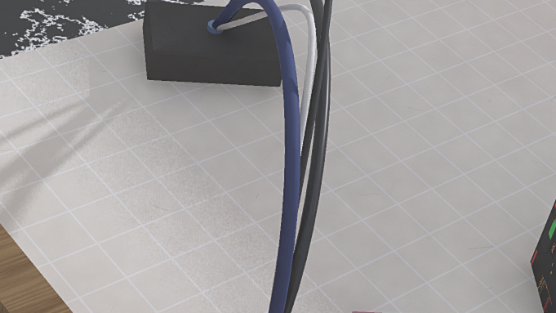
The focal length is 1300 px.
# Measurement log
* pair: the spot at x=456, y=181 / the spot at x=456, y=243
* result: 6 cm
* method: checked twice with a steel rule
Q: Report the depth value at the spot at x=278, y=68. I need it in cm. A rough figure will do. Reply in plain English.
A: The z-distance from the camera to the spot at x=278, y=68 is 89 cm.
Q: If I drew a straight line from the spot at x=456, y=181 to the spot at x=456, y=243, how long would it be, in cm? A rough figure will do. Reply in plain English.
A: The distance from the spot at x=456, y=181 to the spot at x=456, y=243 is 6 cm.
